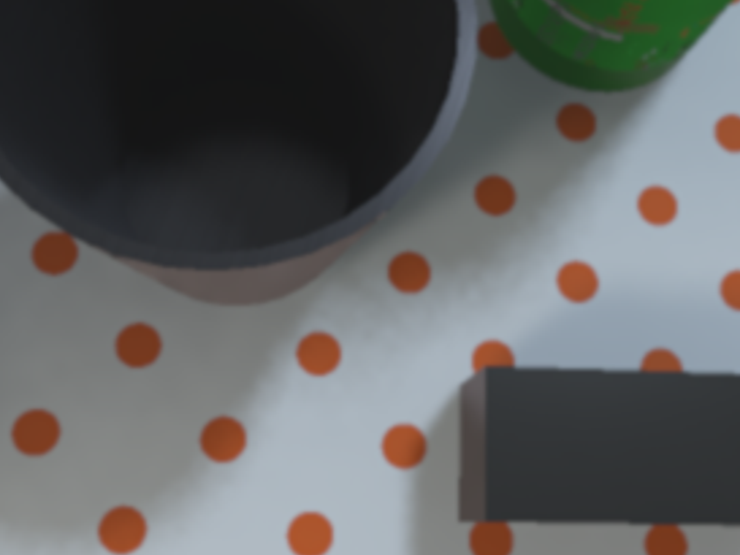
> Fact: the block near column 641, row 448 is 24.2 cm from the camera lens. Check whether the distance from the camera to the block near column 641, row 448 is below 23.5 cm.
no
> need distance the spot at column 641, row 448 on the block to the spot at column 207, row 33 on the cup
14.8 cm
